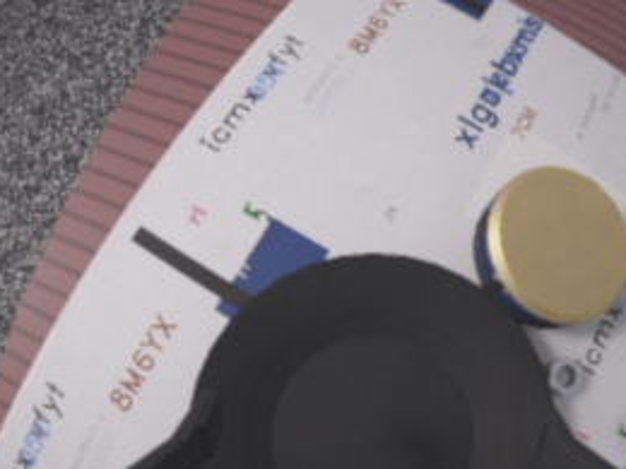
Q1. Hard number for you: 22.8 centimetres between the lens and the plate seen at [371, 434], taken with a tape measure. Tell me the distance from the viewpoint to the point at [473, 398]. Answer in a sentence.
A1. That's 23.1 centimetres.

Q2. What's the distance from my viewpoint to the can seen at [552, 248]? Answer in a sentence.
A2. The camera is 22.3 centimetres from the can seen at [552, 248].

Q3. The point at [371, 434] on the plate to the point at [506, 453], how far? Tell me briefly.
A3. 6.7 centimetres

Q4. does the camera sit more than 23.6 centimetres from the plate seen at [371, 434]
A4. No.

